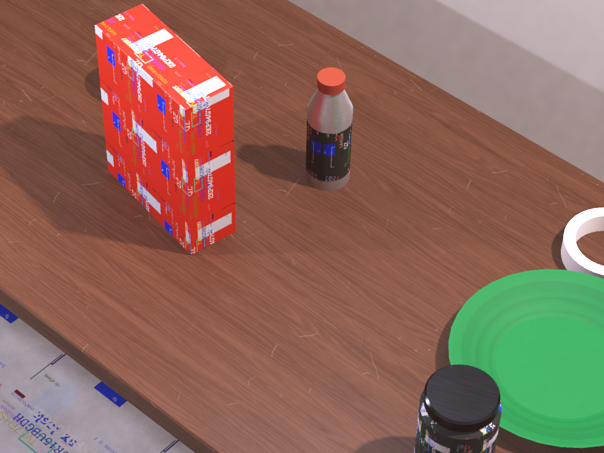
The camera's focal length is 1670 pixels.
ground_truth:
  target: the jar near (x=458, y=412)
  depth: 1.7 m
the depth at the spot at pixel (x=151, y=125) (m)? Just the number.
1.95
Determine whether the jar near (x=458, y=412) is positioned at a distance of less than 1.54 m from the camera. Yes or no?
No
